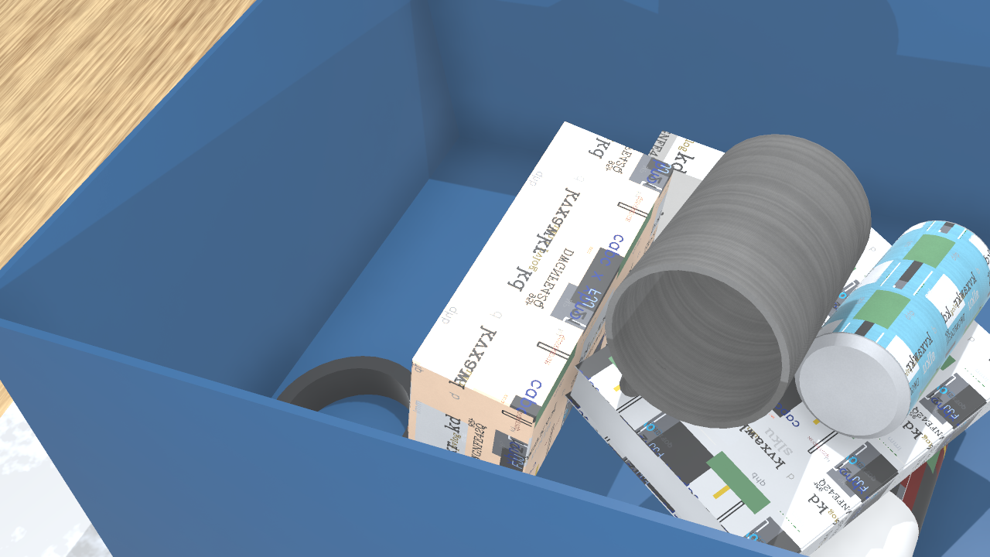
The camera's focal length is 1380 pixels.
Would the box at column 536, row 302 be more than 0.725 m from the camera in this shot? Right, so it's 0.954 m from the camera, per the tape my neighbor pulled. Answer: Yes
